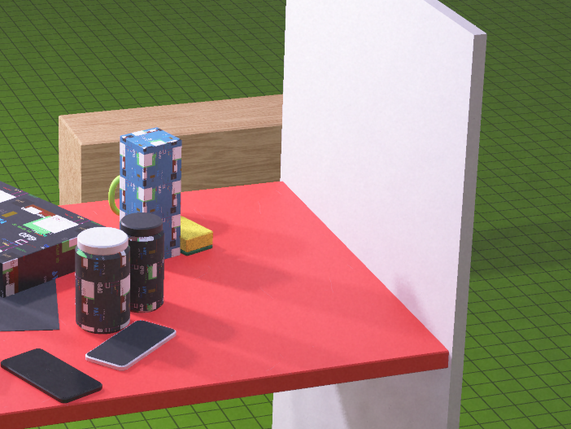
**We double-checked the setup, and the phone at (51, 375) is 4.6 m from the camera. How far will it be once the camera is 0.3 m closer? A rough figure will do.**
4.3 m

